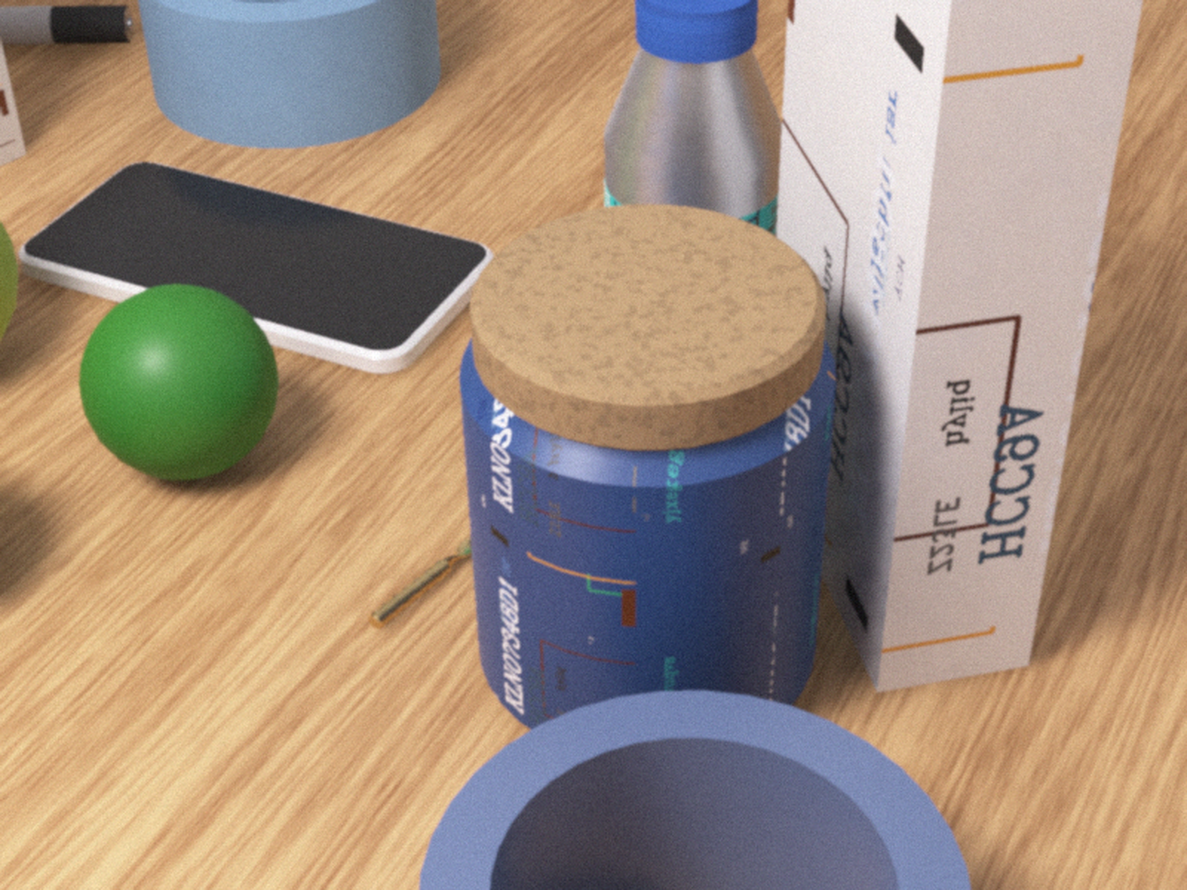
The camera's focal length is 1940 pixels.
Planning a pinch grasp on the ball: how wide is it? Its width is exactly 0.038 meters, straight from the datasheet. 0.038 meters
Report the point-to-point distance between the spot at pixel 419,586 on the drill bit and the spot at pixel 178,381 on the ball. 0.06 meters
